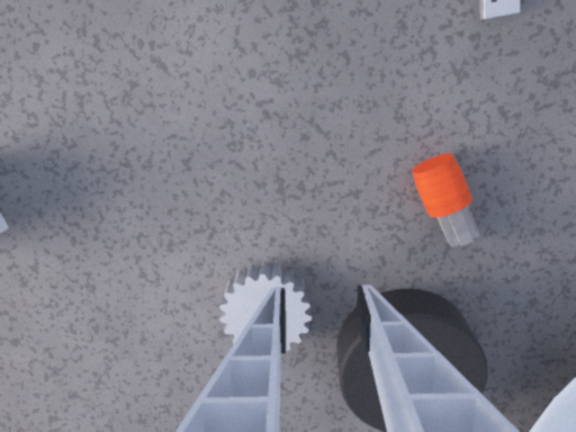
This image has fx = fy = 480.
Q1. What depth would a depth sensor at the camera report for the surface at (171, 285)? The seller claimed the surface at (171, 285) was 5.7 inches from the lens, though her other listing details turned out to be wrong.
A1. ~8.3 inches

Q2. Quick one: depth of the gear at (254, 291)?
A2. ~7.7 inches

